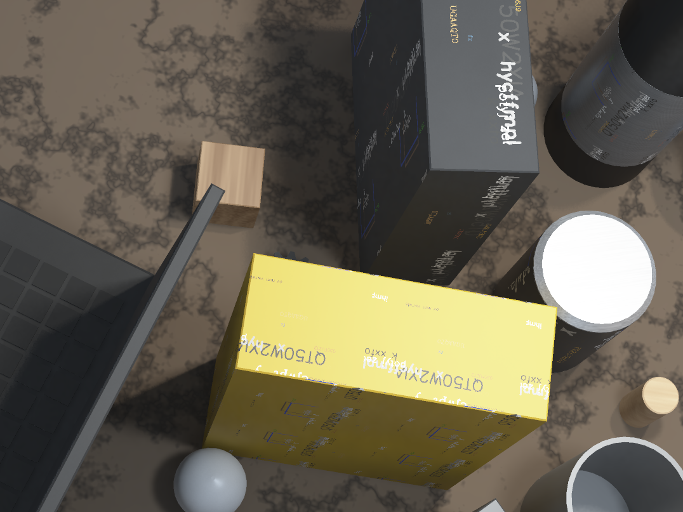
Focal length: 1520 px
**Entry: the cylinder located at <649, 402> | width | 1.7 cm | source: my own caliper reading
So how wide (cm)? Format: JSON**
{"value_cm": 1.7}

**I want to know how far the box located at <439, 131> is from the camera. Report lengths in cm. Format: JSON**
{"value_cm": 58.2}

